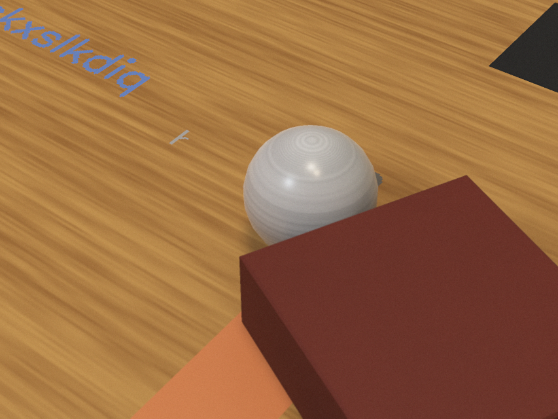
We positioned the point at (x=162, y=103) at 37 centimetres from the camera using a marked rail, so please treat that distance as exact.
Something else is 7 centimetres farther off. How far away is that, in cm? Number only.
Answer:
44
